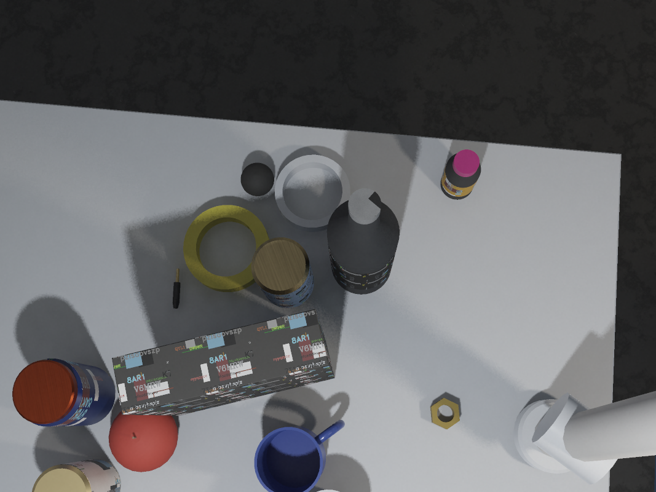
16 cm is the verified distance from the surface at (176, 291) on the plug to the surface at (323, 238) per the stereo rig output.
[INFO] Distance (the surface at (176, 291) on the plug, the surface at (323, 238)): 16 cm
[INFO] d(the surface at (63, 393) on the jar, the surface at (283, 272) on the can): 22 cm
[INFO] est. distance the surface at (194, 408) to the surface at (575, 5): 111 cm
